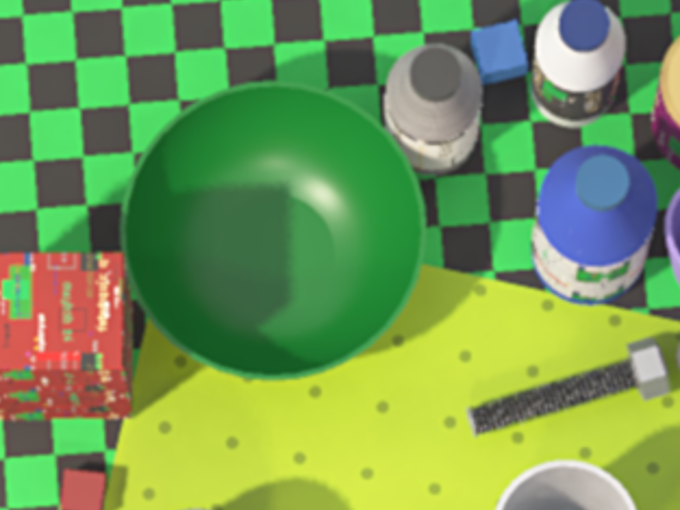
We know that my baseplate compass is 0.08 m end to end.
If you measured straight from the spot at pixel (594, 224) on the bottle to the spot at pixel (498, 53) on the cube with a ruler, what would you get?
~0.2 m
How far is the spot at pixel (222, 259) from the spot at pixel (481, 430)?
~0.19 m
